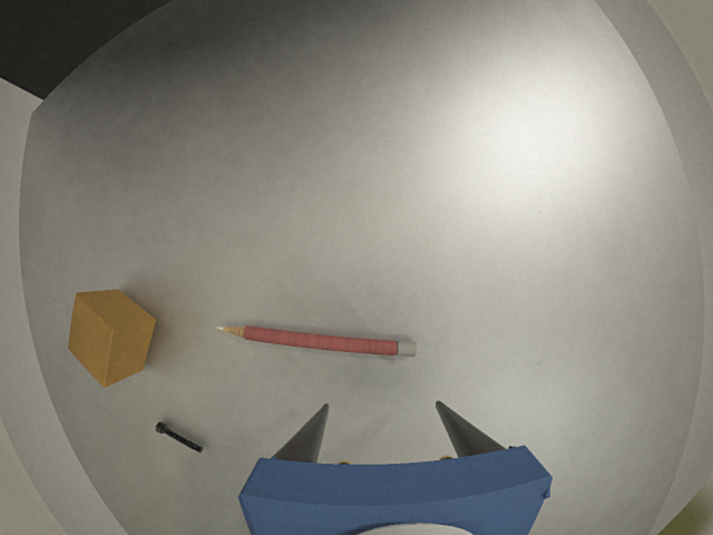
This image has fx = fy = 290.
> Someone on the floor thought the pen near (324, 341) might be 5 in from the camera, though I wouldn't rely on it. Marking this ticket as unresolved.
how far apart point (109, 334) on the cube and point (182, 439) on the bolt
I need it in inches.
Around 4.3 in.
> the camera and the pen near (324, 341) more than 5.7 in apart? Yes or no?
Yes.
